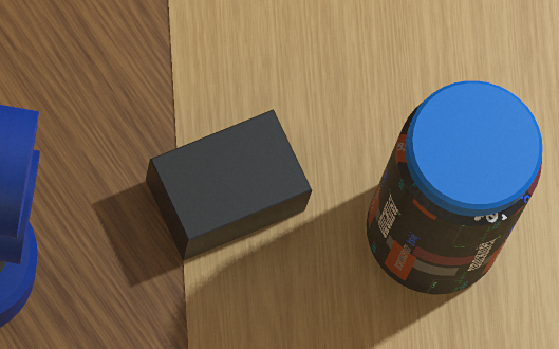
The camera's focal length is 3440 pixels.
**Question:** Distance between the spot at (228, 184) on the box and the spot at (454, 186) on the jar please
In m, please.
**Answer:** Roughly 0.15 meters.

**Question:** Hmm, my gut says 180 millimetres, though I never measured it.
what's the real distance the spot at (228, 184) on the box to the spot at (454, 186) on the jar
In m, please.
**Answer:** Roughly 0.15 meters.

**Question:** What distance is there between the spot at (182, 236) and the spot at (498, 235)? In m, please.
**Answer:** Roughly 0.17 meters.

